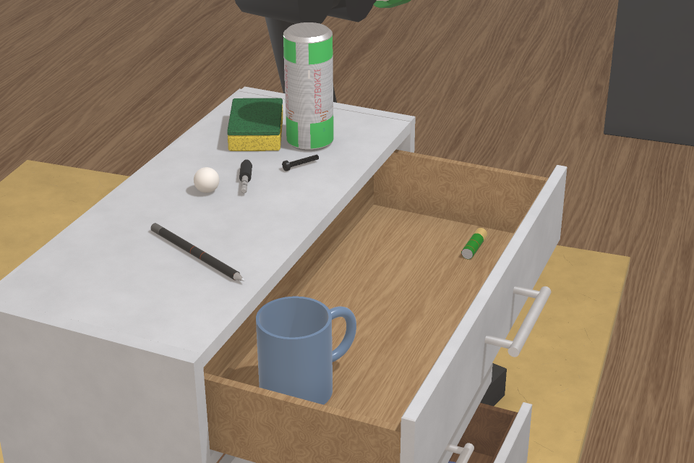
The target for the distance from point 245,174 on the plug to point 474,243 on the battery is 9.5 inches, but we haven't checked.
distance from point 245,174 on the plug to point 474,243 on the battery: 10.8 inches
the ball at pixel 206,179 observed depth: 49.6 inches
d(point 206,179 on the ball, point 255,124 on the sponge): 5 inches
